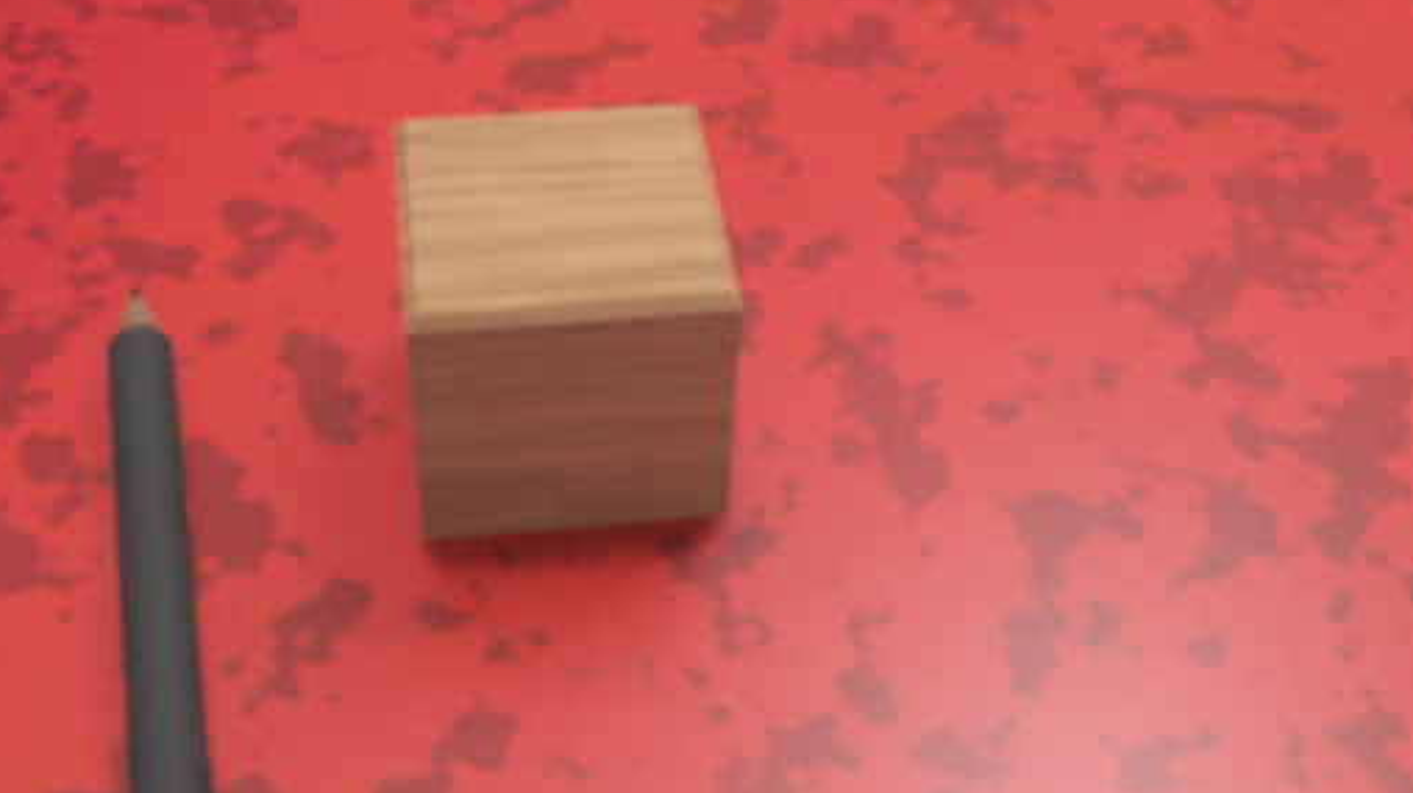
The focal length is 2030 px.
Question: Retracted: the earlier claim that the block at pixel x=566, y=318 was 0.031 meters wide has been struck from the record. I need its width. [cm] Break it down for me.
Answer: Depth ≈ 21.3 cm
Edges: (407, 330), (740, 308)
Apparent size = √((740 − 407)² + (330 − 308)²) = 334 px
Real size = depth × apparent size / focal length = 21.3 × 334 / 2030 = 3.5 cm
